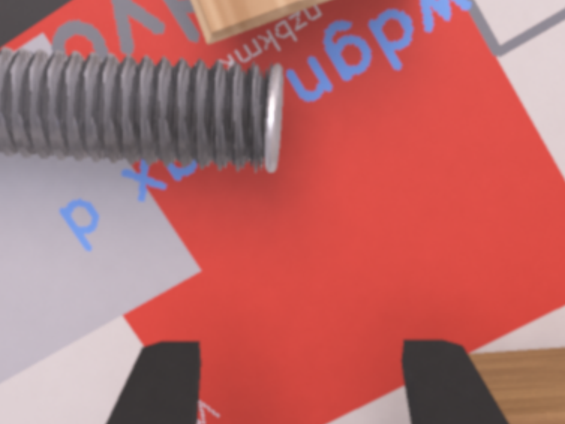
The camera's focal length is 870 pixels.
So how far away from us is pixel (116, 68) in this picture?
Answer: About 0.12 m
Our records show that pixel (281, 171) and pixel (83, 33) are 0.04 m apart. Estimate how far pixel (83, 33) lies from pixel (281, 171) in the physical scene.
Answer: 0.04 m
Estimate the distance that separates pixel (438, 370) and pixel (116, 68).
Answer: About 0.061 m
